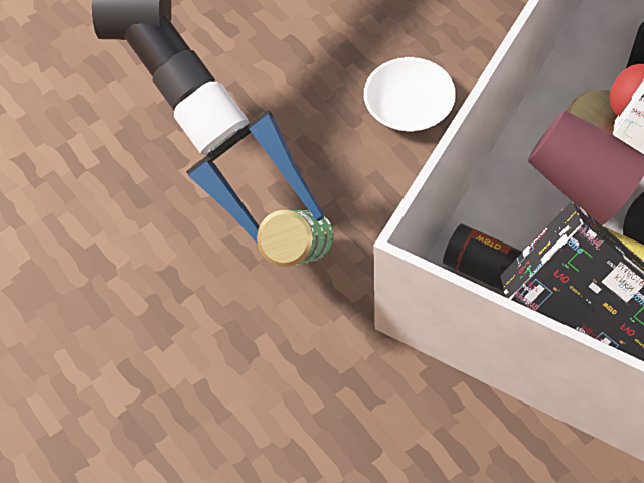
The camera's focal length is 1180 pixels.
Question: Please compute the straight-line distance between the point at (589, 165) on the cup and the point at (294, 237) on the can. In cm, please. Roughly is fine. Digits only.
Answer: 30

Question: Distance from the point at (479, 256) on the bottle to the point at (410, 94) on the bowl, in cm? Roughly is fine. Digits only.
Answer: 25

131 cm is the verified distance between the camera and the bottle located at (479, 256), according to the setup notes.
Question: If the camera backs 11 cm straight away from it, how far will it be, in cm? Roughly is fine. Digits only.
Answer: 142

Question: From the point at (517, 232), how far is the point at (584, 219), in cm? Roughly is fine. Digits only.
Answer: 21

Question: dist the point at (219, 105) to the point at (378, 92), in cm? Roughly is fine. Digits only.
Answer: 28

